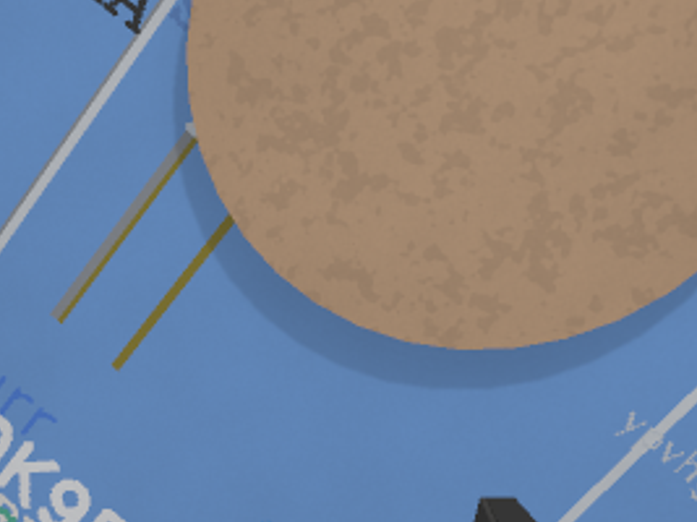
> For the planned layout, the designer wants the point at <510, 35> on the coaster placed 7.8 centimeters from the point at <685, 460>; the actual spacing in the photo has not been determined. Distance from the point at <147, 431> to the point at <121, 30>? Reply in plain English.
roughly 6.7 centimeters
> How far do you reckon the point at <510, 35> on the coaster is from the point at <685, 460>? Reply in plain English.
About 6.9 centimeters, straight-line.
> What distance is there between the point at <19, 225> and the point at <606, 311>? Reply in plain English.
9.4 centimeters or so.
